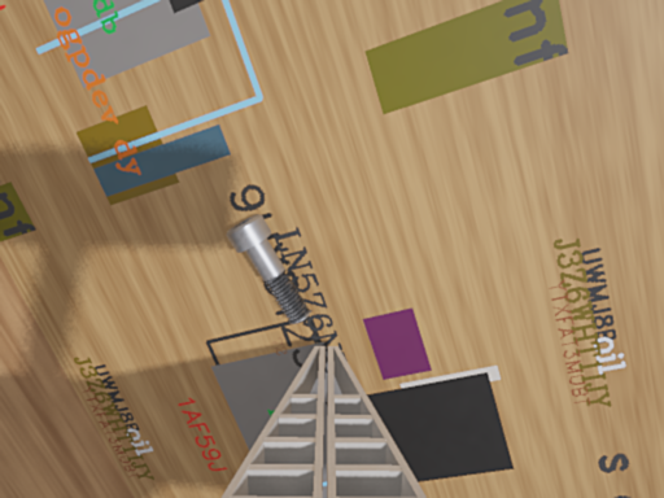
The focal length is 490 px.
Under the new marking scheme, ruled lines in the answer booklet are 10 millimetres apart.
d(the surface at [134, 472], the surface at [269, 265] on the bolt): 119 millimetres
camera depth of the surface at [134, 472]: 200 millimetres
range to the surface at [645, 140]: 129 millimetres
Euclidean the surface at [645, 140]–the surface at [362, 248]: 82 millimetres
